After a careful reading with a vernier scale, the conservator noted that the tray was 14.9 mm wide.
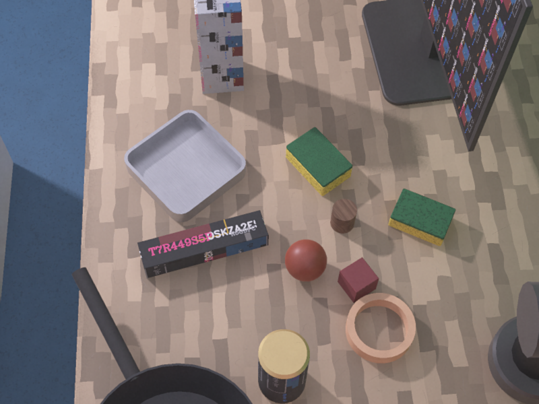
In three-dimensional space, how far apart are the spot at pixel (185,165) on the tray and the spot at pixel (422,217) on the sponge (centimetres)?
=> 37.6 cm
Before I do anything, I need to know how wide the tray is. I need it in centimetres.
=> It looks closer to 14.9 cm, so I'd double-check that 14.9 mm.
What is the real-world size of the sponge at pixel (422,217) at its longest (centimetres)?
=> 8.5 cm
